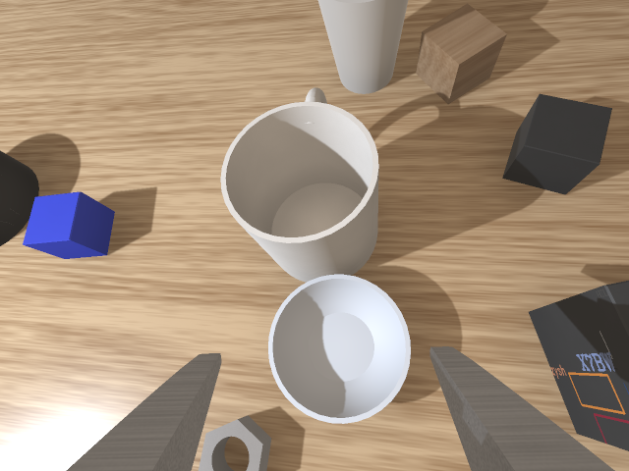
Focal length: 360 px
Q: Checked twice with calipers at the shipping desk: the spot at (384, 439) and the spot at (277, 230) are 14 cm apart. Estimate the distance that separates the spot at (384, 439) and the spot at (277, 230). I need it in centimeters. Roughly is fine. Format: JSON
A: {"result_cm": 14}
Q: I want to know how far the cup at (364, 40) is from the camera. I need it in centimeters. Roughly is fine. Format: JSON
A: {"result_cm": 22}
